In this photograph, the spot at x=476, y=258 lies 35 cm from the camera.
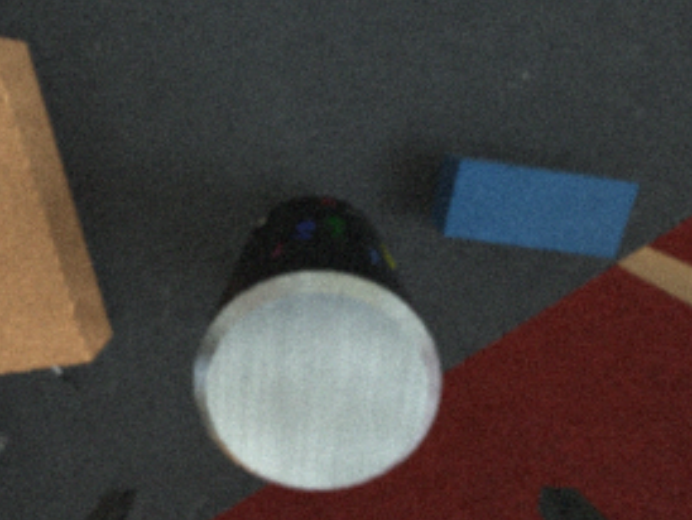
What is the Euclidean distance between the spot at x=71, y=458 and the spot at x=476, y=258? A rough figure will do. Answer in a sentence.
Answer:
The direct distance between the spot at x=71, y=458 and the spot at x=476, y=258 works out to 31 cm.
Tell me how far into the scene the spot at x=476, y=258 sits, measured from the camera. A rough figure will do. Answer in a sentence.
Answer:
The distance between the lens and the spot at x=476, y=258 is 35 cm.
